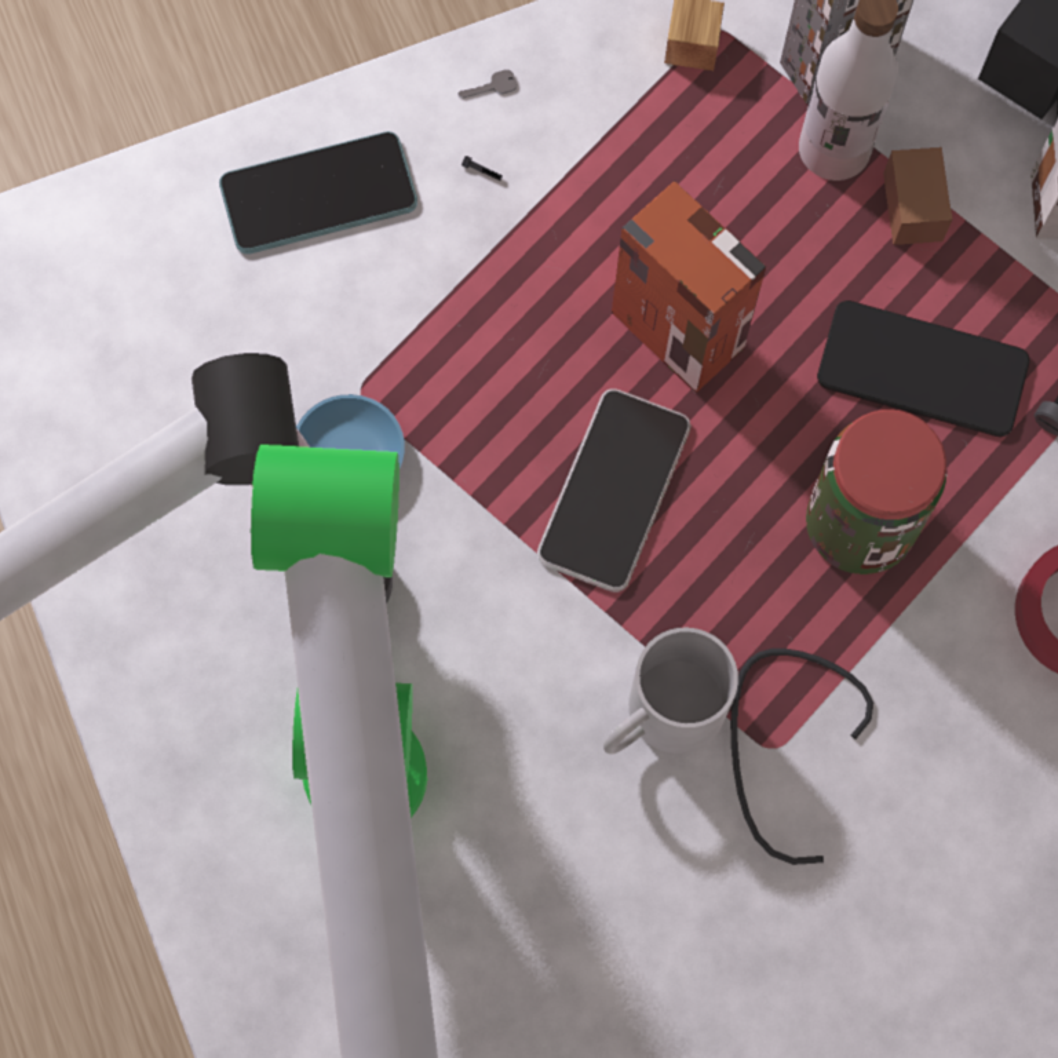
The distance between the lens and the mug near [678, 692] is 6 ft.
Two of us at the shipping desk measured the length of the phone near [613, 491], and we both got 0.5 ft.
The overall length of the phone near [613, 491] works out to 0.5 ft.
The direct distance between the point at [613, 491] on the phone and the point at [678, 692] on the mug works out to 0.5 ft.
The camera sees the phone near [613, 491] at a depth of 6 ft.
